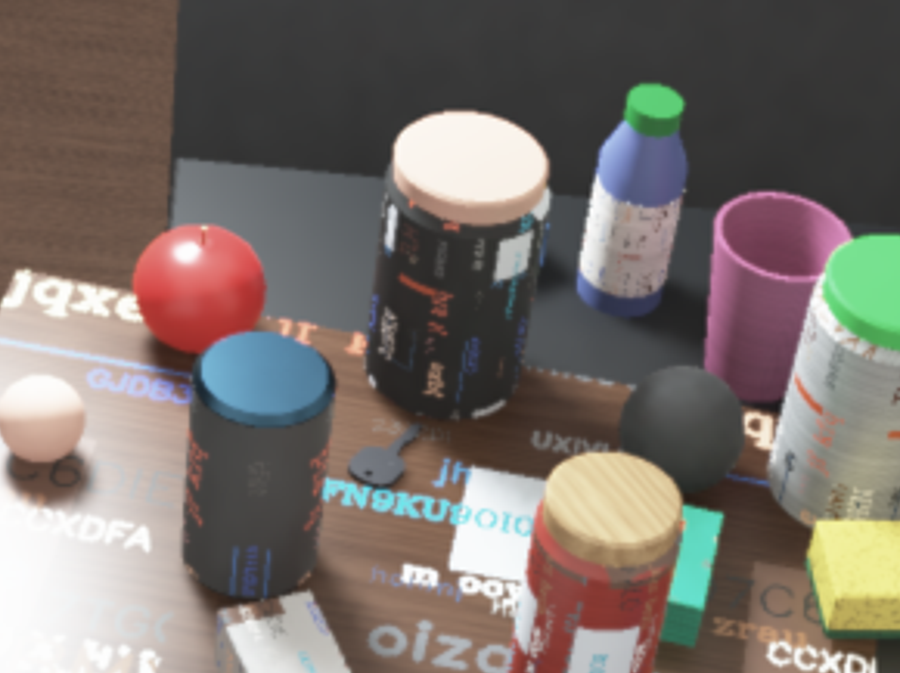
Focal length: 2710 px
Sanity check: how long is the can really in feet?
About 0.4 feet
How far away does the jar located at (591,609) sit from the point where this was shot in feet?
About 3.9 feet
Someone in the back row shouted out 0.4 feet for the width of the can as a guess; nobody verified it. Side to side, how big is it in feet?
About 0.2 feet
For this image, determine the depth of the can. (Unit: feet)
About 4.1 feet
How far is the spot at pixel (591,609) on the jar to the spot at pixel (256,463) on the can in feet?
About 0.6 feet
